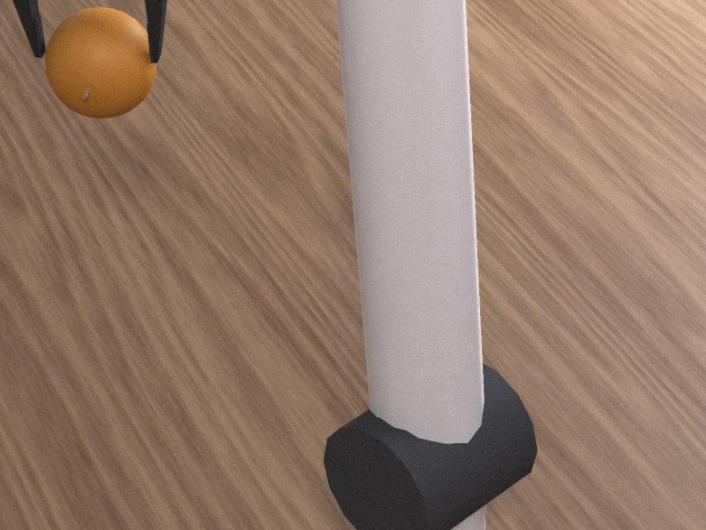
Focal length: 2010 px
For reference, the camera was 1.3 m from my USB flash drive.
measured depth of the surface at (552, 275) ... 1.783 m
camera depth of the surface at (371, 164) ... 1.136 m
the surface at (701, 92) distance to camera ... 2.046 m
